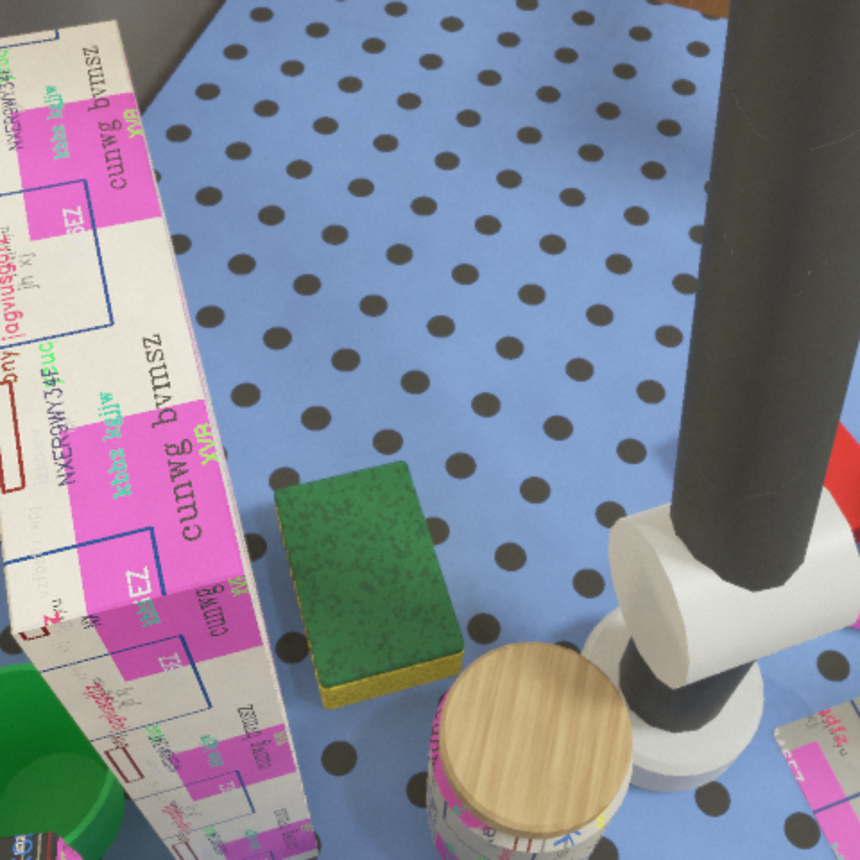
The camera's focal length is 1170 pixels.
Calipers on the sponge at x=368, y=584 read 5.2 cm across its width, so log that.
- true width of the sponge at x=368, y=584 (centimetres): 5.2
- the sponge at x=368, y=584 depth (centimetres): 41.4
